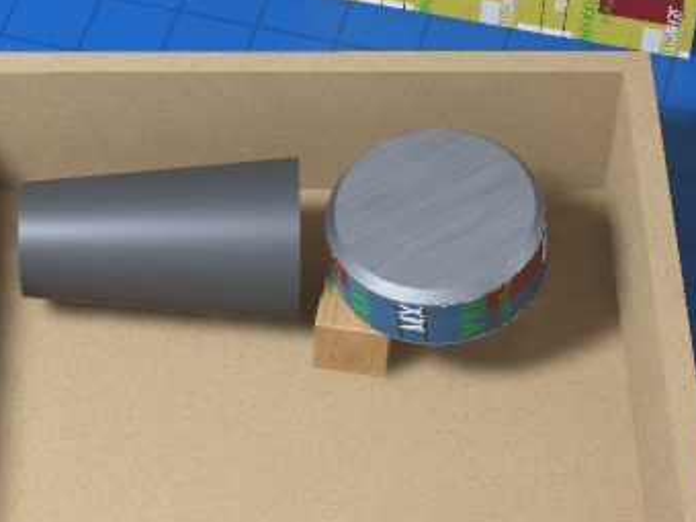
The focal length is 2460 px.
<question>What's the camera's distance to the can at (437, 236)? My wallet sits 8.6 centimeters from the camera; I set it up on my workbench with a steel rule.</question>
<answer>94 centimeters</answer>
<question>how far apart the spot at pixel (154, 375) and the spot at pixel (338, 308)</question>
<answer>7.9 centimeters</answer>
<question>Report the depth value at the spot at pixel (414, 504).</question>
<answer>94.3 centimeters</answer>
